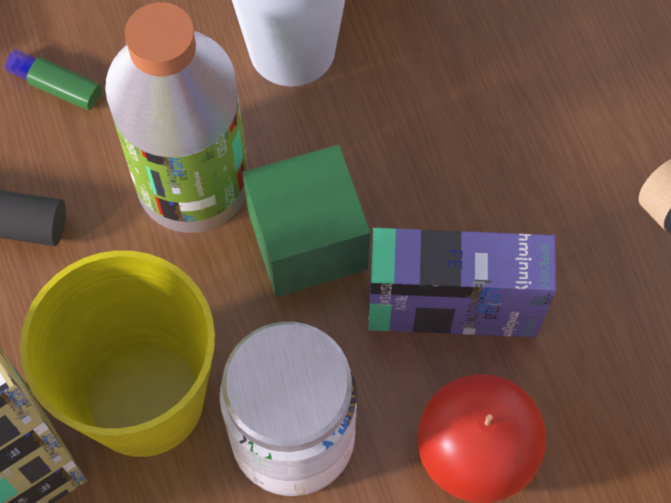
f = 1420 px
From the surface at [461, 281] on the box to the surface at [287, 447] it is 12 cm.
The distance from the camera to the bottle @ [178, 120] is 65 cm.
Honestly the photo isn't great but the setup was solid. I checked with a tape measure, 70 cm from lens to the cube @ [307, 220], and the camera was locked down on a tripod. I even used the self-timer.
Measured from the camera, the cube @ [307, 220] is 70 cm away.
